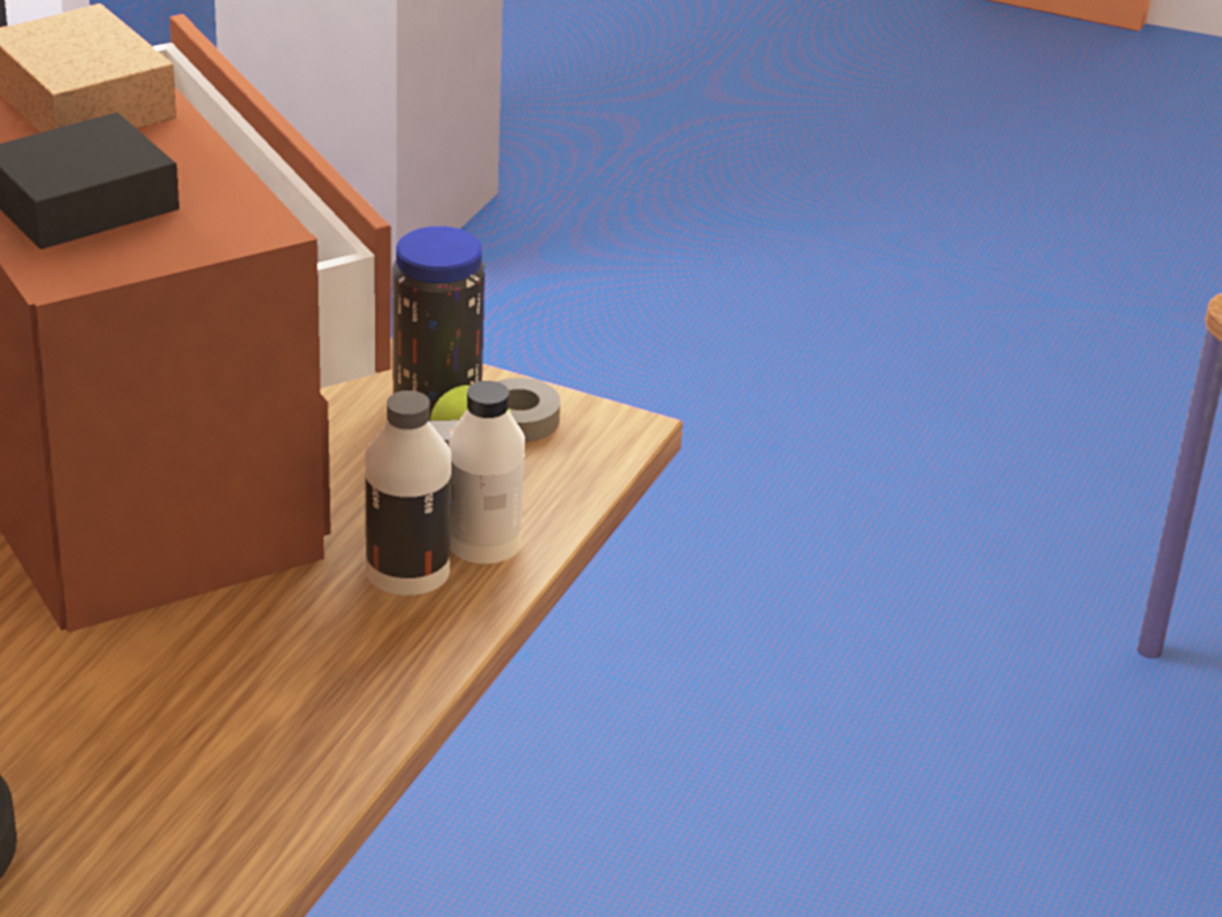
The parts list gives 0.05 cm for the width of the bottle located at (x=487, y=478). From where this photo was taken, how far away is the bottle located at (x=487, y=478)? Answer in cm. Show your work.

0.05 cm can't be right, so I'll go by the picture.
Physical span ~ 5.1 cm
Opposite edges: (451, 472), (522, 472)
Span in pixels = 522 - 451 = 71 px
Focal length ~ 2550 px
Depth = focal length * physical span / span in pixels = 2550 * 5.1 / 71 = 183.2 cm
